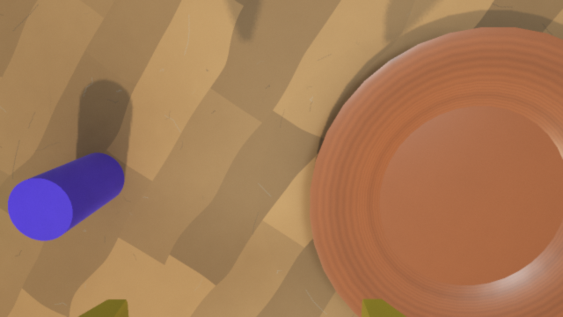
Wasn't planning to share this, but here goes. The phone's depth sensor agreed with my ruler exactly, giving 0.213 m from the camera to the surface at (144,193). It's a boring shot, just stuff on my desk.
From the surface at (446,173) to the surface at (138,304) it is 0.169 m.
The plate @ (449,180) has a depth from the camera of 0.205 m.
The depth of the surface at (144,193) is 0.213 m.
